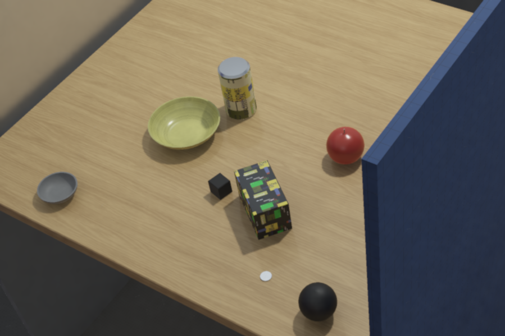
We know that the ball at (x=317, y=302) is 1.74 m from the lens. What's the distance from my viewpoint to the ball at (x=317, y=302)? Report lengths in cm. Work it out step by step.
Distance ≈ 174.0 cm (given)
Answer: 174.0 cm
